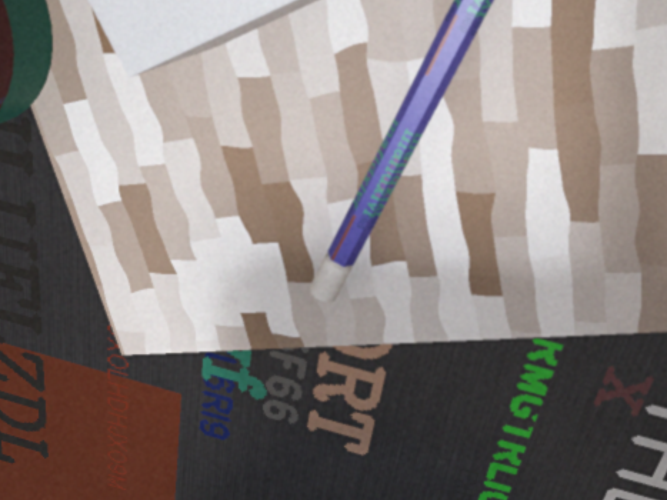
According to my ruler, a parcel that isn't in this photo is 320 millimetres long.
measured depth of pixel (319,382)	204 millimetres.
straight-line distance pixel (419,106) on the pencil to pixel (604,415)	97 millimetres.
